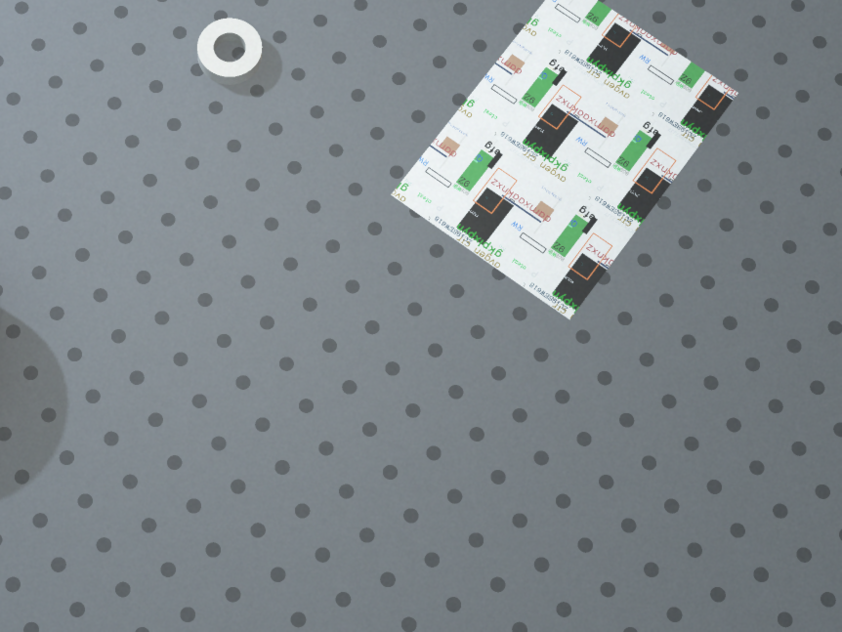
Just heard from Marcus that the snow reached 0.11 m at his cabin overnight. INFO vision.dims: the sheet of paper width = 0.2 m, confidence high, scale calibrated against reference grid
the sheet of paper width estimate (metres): 0.2
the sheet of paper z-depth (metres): 2.1
